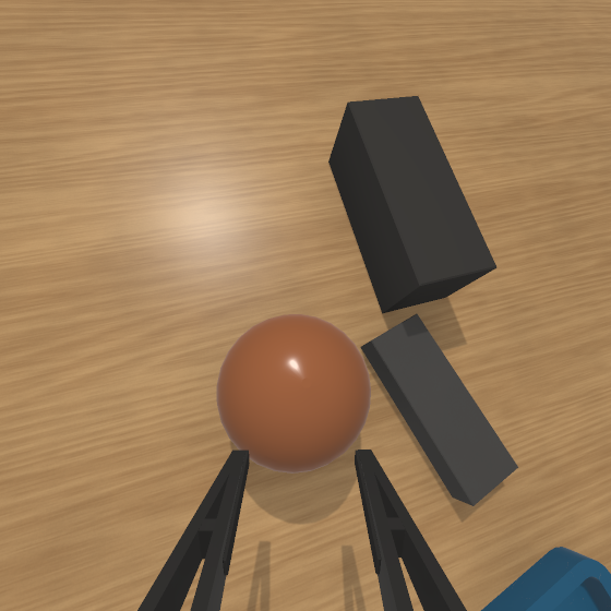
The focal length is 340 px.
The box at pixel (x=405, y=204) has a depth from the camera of 17 cm.
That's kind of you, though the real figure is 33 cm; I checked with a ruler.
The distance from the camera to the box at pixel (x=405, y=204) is 33 cm.
